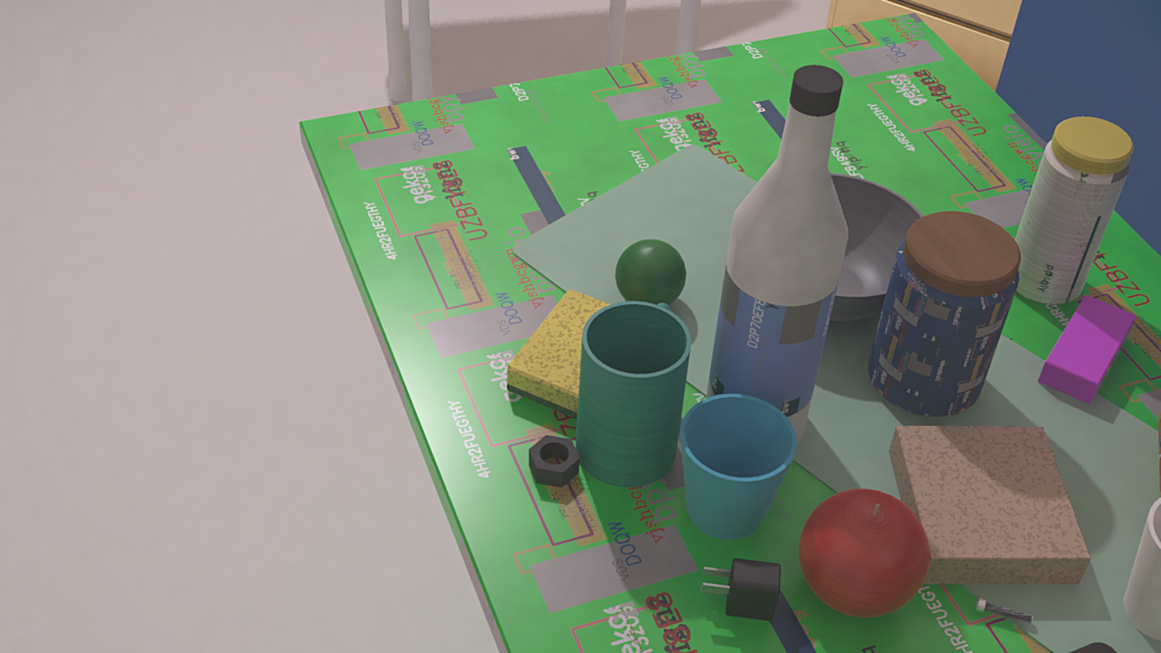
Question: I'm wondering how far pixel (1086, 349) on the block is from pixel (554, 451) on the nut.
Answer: About 0.423 metres.

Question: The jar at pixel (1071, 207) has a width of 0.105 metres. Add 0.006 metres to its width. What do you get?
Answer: 0.111 metres.

